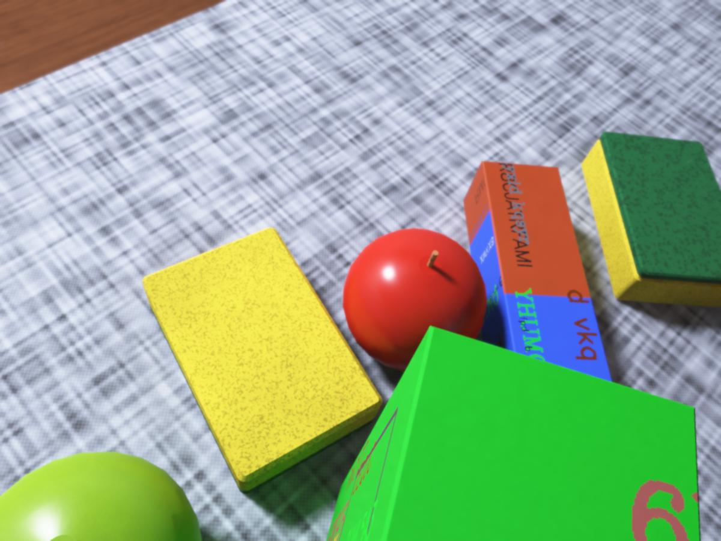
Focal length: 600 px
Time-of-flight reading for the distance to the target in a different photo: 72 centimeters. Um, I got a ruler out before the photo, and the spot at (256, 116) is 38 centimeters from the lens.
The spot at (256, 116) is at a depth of 38 centimeters.
